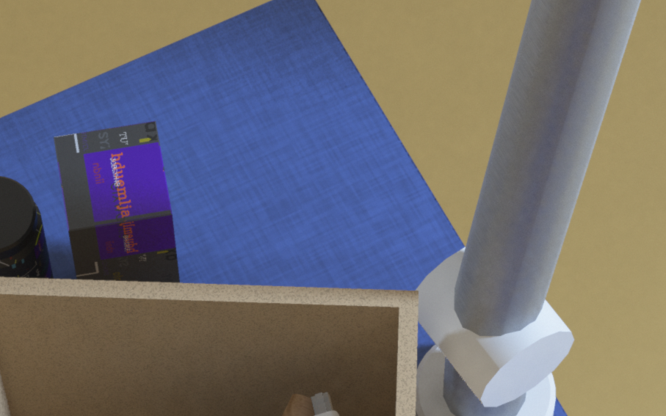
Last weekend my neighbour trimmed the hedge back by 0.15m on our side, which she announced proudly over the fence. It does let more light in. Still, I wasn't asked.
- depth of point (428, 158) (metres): 3.15
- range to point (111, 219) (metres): 1.92
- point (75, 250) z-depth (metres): 1.94
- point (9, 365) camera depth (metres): 1.97
